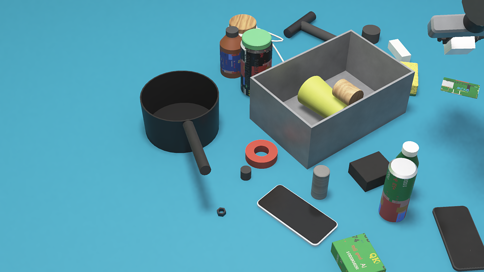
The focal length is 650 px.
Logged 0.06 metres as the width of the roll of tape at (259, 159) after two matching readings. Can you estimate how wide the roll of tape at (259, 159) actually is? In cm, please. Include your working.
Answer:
Actual size ≈ 6.0 cm (given)
There's nothing to calculate: the width is 6.0 cm.
